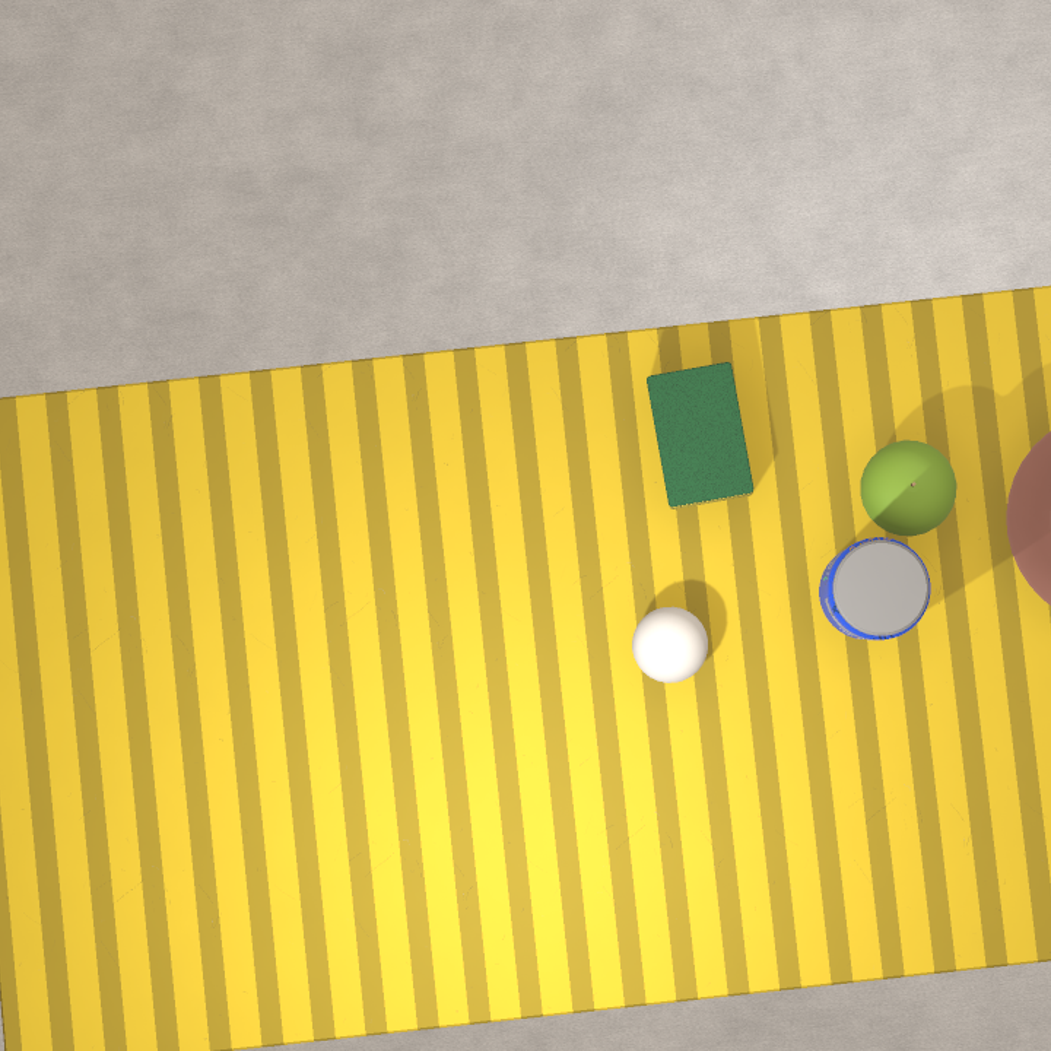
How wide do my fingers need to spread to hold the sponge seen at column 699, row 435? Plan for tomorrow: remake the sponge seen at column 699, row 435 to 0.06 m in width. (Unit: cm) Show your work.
Distance from the camera ≈ 155.3 cm
Opposite edges: (657, 443), (742, 428)
Size in pixels = √((742 - 657)² + (443 - 428)²) = 86 px
Focal length ≈ 2090 px
True size = distance from the camera · size in pixels / focal length = 155.3 · 86 / 2090 = 6.4 cm
